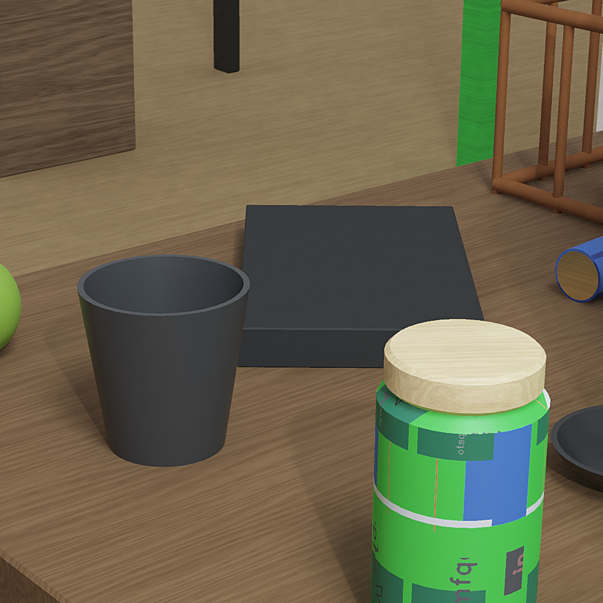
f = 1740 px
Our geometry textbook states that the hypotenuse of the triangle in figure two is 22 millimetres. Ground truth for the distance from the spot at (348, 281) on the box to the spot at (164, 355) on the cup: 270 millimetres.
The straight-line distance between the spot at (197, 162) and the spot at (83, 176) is 295 millimetres.
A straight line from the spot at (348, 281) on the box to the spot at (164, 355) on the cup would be 270 millimetres long.
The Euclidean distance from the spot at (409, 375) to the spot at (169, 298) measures 309 millimetres.
